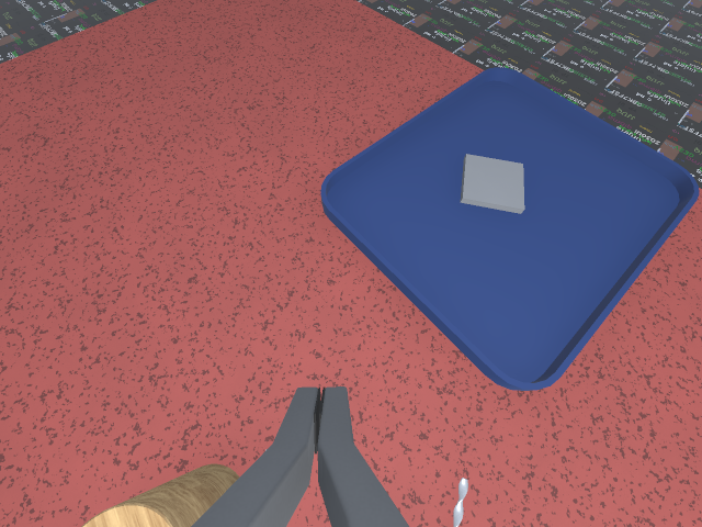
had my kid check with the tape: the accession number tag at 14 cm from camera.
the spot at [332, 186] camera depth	30.4 cm.
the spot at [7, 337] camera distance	23.9 cm.
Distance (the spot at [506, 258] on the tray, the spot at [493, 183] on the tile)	8.1 cm.
